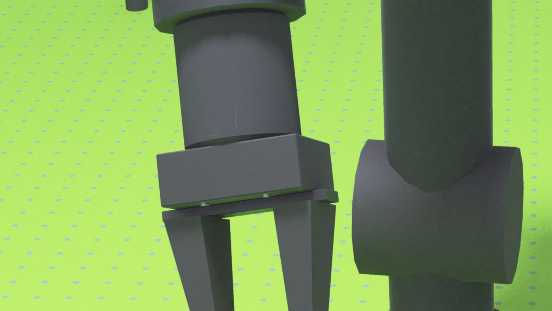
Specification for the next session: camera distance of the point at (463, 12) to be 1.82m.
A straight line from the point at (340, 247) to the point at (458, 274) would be 0.32m long.
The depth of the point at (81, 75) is 2.17m.
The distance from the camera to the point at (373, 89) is 2.08m.
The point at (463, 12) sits 1.35m from the camera.
